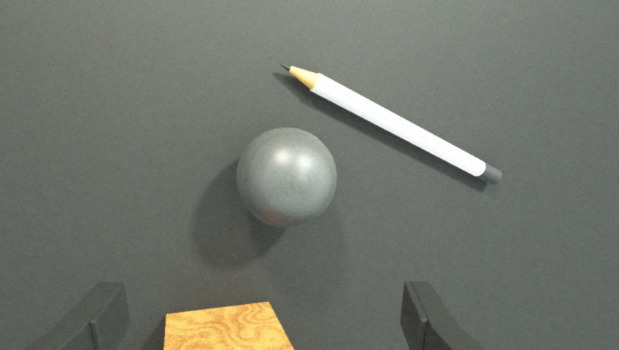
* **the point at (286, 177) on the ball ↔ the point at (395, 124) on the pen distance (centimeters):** 7.6
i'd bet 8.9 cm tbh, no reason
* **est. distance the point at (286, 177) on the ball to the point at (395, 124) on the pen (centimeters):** 7.6
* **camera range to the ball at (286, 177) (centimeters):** 15
